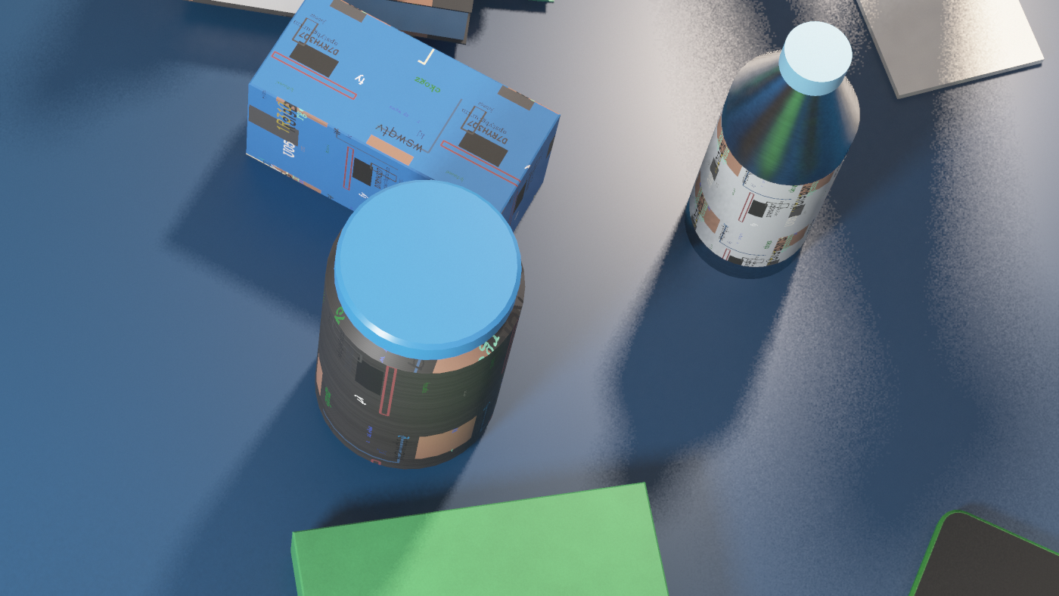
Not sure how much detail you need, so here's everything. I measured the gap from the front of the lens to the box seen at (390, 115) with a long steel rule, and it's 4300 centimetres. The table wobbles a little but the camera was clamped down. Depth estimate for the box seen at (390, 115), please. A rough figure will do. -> 4300 centimetres can't be right. It looks like about 129 centimetres.
